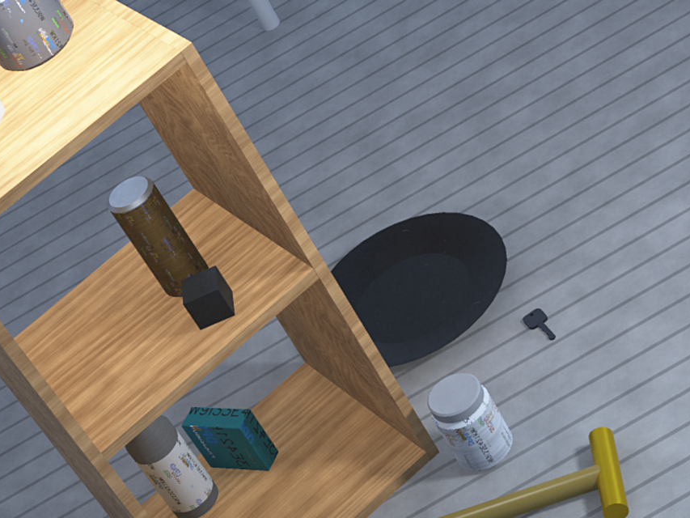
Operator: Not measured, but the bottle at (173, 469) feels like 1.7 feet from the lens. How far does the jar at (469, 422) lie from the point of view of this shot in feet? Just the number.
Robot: 7
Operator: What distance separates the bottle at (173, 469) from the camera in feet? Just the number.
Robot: 7.4
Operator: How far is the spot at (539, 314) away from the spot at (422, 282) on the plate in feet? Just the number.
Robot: 0.6
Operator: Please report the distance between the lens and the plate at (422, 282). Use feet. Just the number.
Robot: 8
